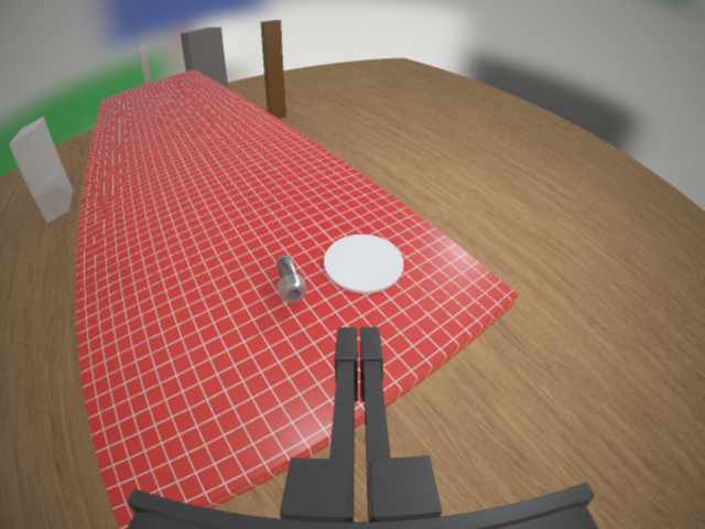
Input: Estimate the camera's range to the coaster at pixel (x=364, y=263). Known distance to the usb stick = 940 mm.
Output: 406 mm.
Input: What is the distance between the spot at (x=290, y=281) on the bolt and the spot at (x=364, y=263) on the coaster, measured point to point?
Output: 101 mm.
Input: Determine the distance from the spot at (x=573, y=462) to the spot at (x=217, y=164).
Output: 1407 mm.
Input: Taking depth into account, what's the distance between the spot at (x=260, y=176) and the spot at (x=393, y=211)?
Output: 245 mm.
